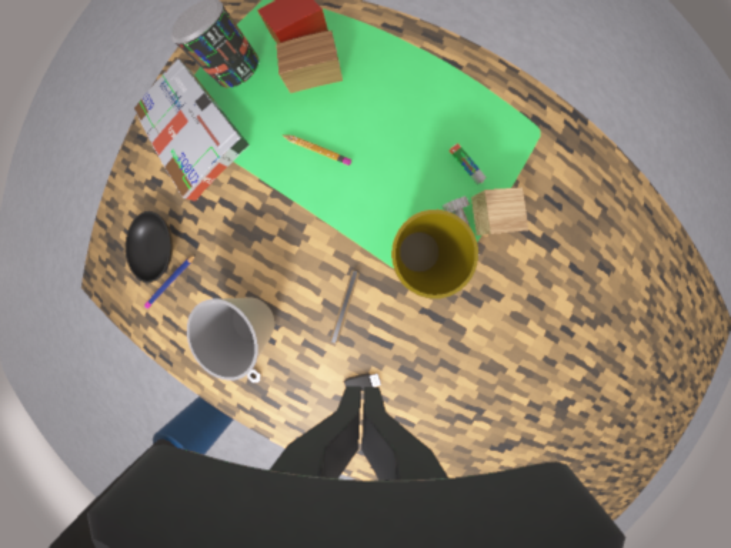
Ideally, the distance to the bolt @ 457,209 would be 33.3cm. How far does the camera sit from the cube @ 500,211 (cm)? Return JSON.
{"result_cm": 25.7}
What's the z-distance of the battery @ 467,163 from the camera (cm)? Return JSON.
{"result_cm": 28.3}
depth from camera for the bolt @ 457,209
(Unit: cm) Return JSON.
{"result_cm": 27.5}
